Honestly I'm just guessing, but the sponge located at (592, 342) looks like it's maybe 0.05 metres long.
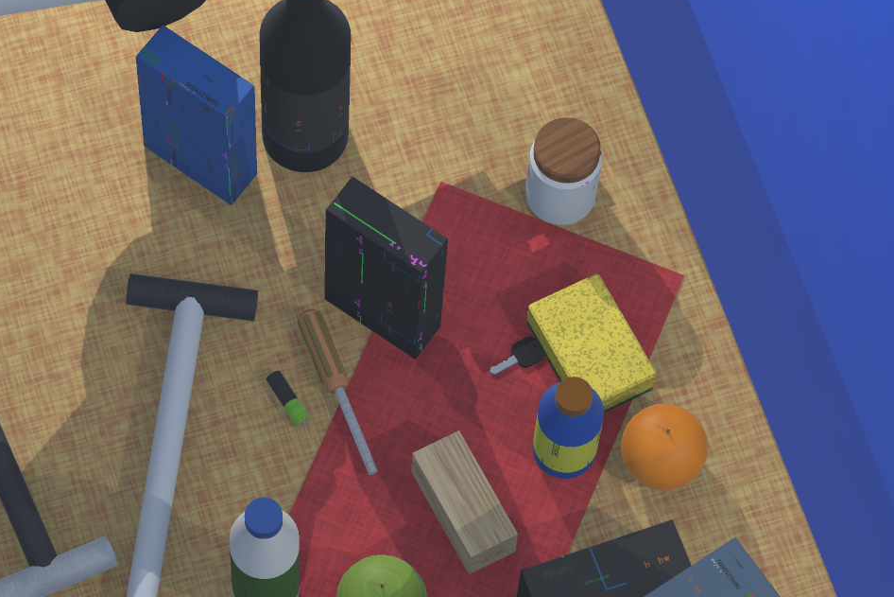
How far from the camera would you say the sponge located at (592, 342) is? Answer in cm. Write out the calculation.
Real size ≈ 11.0 cm
Edges: (559, 291), (623, 403)
Size in pixels = √((623 - 559)² + (403 - 291)²) = 129 px
Focal length ≈ 3640 px
Distance = focal length · real size / size in pixels = 3640 · 11.0 / 129 = 310.4 cm
